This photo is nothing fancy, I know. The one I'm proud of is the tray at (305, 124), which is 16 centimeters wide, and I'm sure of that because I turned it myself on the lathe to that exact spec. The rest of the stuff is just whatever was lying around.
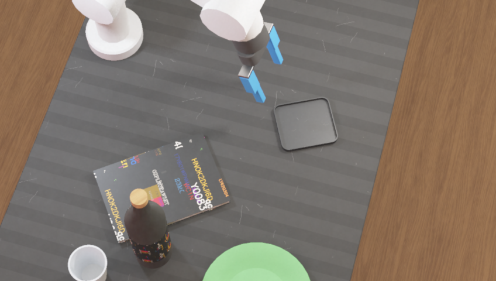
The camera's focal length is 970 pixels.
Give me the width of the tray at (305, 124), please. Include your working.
Actual size ≈ 16.0 cm, as given
No estimate is needed, so the answer is 16.0 cm.
